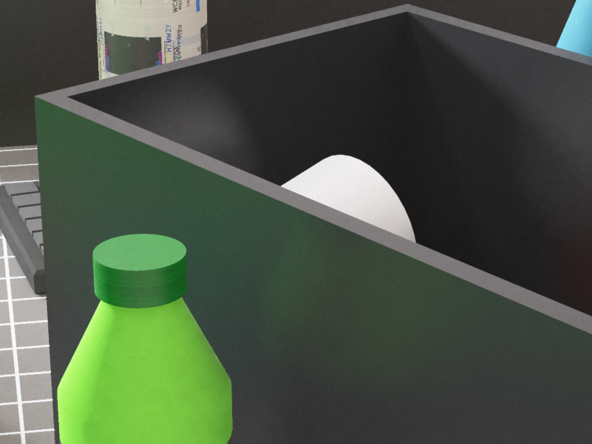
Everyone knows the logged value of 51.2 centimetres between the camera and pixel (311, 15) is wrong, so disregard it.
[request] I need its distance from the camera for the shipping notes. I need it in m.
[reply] about 1.274 meters
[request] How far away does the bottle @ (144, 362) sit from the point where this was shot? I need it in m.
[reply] about 0.58 meters
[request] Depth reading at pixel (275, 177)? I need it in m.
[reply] about 0.789 meters
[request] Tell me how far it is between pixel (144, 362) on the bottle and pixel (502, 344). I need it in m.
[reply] about 0.117 meters
